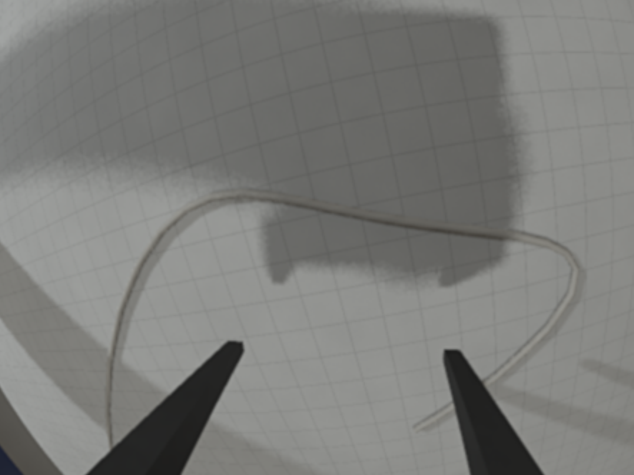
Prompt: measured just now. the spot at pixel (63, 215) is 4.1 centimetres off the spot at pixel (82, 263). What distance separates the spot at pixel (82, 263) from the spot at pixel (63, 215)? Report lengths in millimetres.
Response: 41mm

